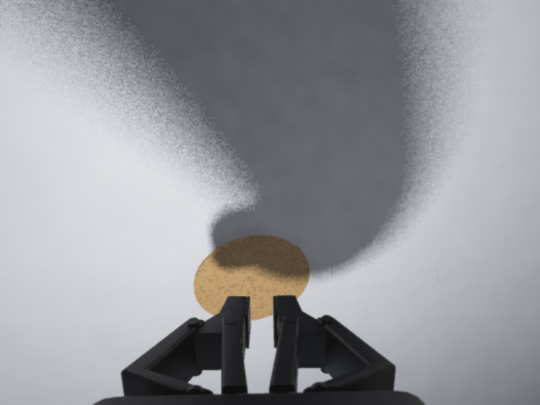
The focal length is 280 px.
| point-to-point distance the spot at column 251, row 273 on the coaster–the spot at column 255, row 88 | 14.5 centimetres |
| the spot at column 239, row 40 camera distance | 14.7 centimetres |
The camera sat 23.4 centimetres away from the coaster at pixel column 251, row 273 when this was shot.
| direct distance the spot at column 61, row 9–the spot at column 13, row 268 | 16.7 centimetres |
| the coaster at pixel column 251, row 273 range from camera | 23.4 centimetres |
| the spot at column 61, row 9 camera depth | 12.7 centimetres |
